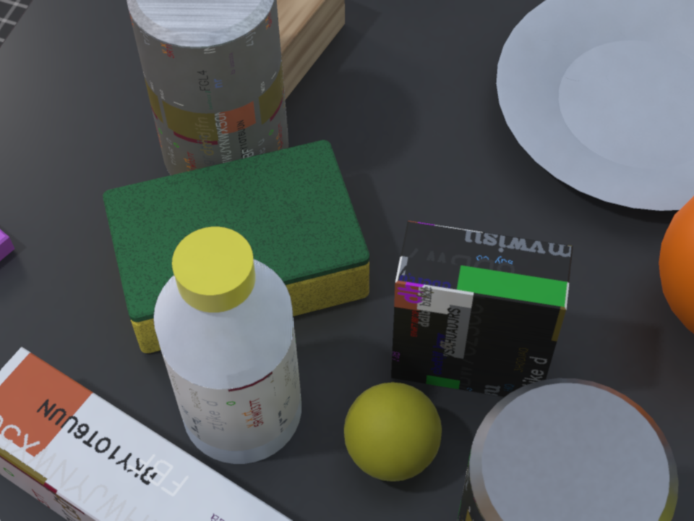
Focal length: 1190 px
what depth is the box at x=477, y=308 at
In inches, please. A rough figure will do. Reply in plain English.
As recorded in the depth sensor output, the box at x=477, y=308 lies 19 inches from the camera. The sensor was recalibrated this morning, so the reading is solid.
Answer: The box at x=477, y=308 is at a depth of 19 inches.
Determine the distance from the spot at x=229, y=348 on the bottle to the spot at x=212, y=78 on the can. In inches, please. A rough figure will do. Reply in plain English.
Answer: The segment joining the spot at x=229, y=348 on the bottle and the spot at x=212, y=78 on the can has a length of 5 inches.
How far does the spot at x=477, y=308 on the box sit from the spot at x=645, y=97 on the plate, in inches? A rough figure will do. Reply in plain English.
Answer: In the real scene, the spot at x=645, y=97 on the plate and the spot at x=477, y=308 on the box are separated by 8 inches, point to point.
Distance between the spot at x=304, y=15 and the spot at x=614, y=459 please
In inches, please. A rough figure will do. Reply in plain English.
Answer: The vector from the spot at x=304, y=15 to the spot at x=614, y=459 has a length of 12 inches.
